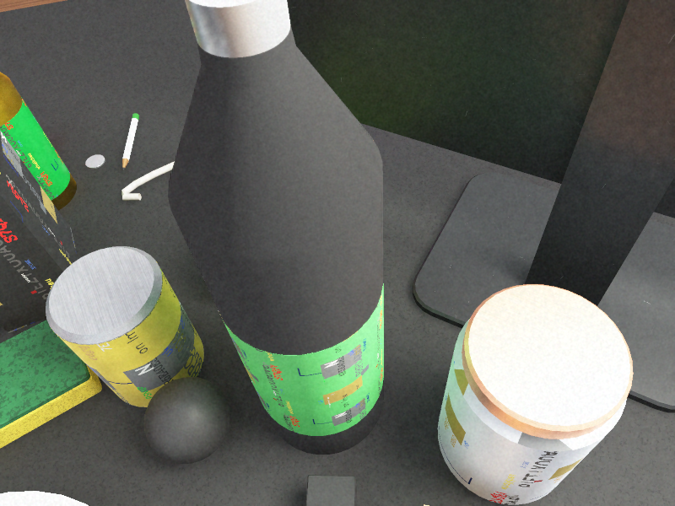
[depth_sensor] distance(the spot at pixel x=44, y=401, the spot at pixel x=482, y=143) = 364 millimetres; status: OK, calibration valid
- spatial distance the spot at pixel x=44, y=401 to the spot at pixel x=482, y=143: 364 millimetres
